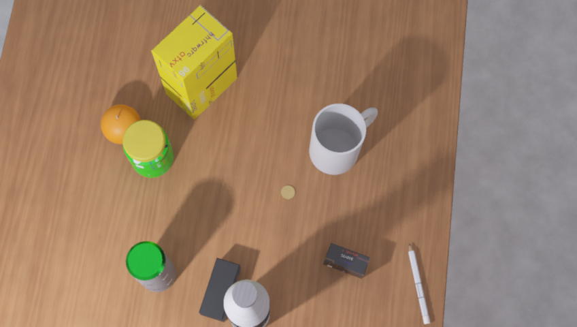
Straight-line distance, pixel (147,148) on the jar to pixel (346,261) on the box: 327 mm.
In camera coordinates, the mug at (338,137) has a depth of 1305 mm.
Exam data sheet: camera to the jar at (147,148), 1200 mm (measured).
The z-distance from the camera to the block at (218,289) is 1205 mm.
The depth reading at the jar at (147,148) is 1200 mm.
